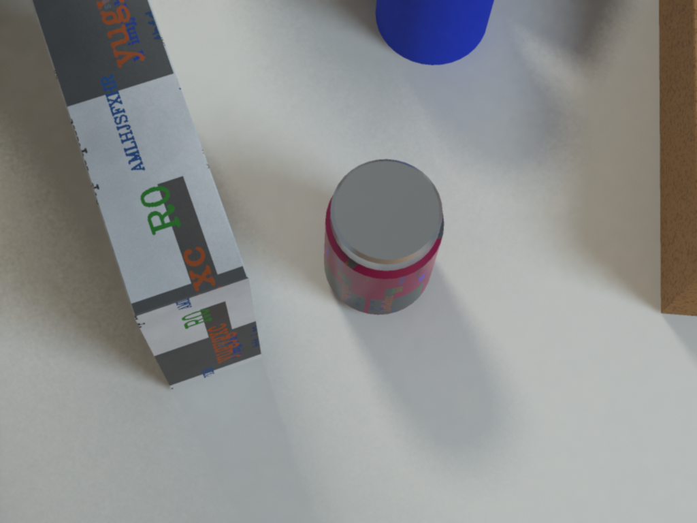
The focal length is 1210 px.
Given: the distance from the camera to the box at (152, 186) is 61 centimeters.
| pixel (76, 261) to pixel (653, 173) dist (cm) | 38 |
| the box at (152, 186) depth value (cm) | 61 |
